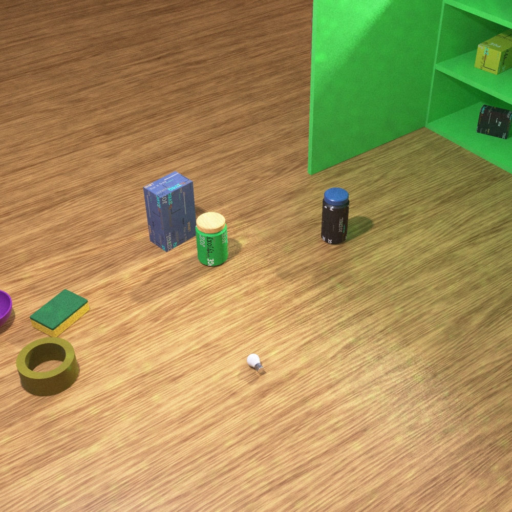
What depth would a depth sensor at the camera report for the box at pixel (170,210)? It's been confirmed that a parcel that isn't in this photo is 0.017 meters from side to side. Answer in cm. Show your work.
True size ≈ 11.0 cm
Edge pixels: (147, 214), (194, 208)
Size in the image = √((194 - 147)² + (214 - 208)²) = 47 px
Focal length ≈ 750 px
Depth = focal length × true size / size in the image = 750 × 11.0 / 47 = 175.5 cm
